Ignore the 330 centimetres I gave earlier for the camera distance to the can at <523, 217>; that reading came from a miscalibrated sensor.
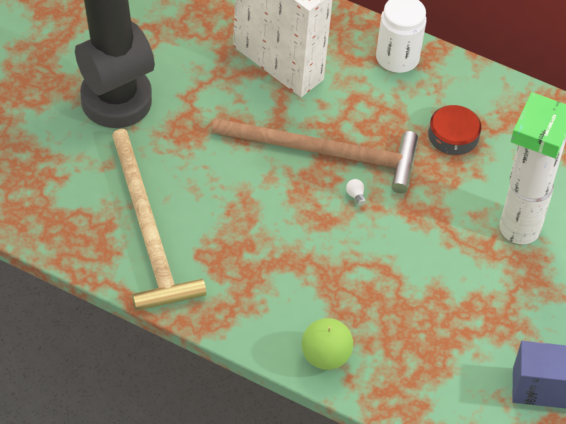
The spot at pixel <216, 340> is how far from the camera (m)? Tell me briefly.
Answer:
Somewhere near 2.58m.
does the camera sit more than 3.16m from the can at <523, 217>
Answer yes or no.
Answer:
no
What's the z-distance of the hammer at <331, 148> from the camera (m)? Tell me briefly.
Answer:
It's about 2.78m away.
